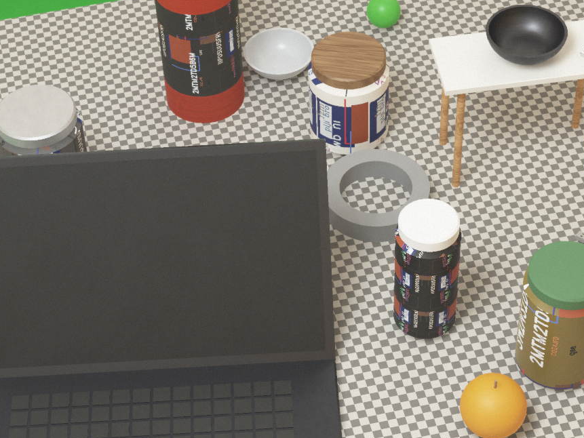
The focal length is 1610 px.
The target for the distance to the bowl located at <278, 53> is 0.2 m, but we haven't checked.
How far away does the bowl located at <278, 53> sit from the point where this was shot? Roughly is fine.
1.9 m
